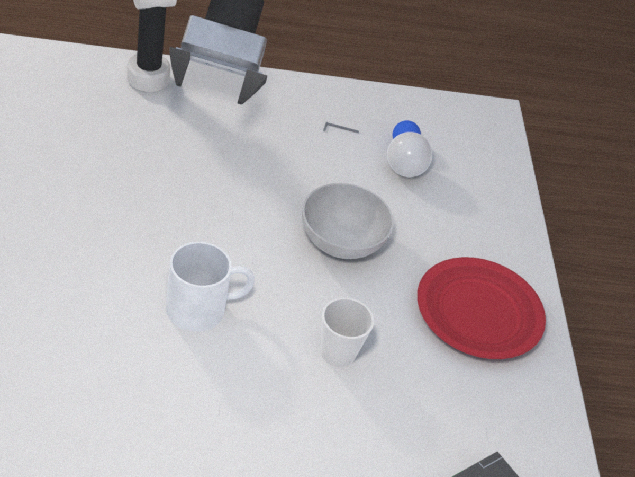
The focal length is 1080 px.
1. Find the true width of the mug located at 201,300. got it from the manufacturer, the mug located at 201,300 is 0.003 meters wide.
It looks closer to 0.09 meters, so I'd double-check that 0.003 meters.
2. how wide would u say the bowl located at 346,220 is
approx. 0.14 meters
